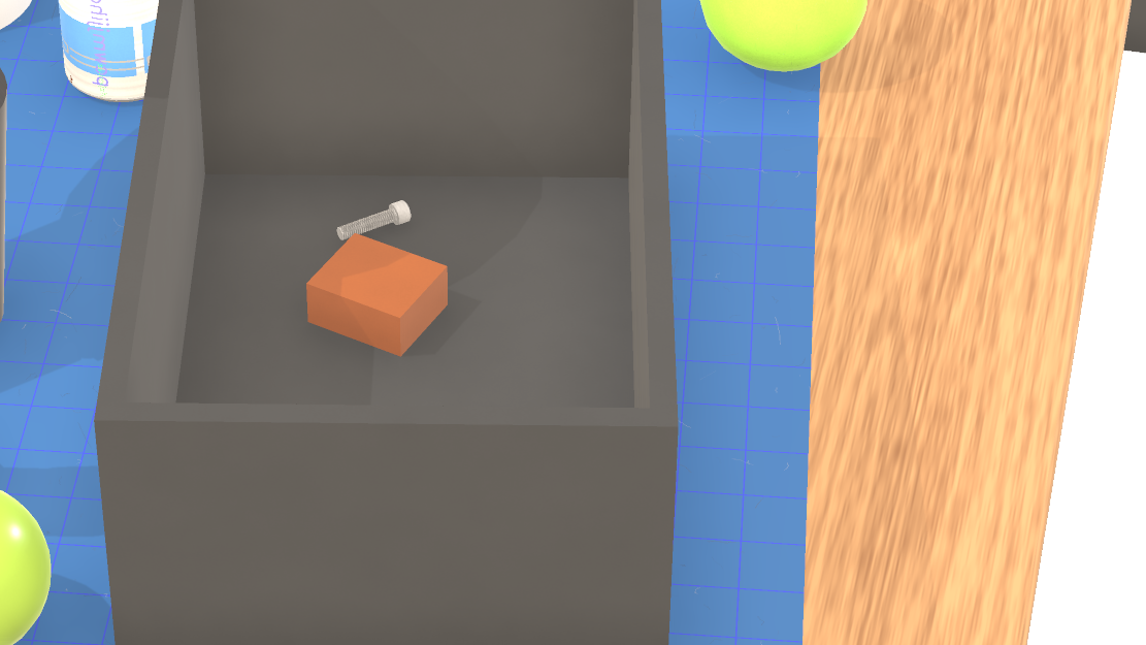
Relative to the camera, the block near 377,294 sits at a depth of 141 cm.
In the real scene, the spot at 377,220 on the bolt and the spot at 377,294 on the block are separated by 7 cm, point to point.
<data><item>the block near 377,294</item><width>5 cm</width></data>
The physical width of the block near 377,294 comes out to 5 cm.
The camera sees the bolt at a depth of 143 cm.
